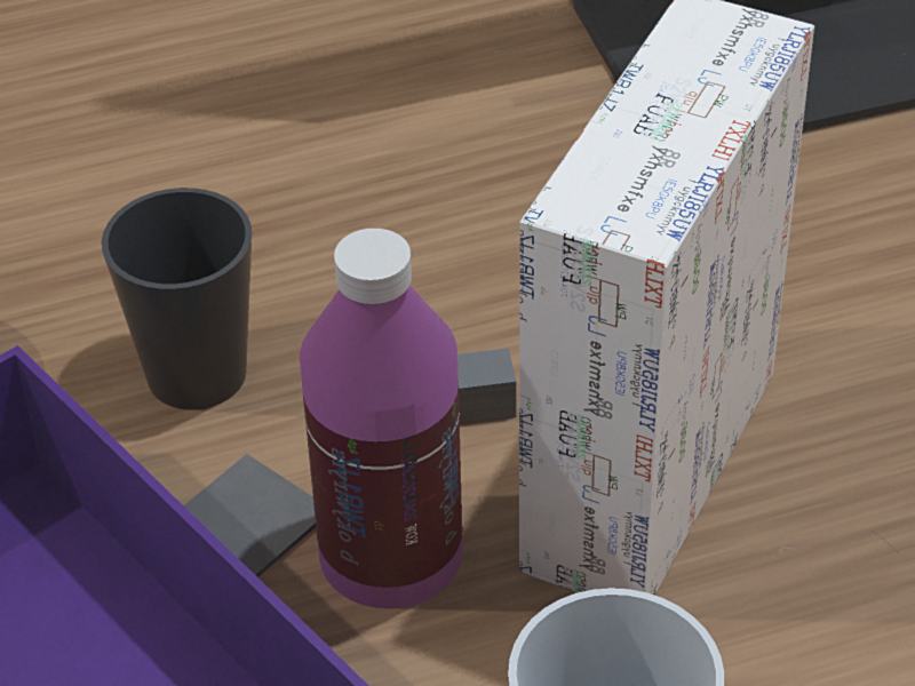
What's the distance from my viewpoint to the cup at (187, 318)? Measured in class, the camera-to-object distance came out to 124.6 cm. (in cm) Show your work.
Distance from the camera = 124.6 cm (from the question)
There's nothing to calculate: the depth is 124.6 cm.
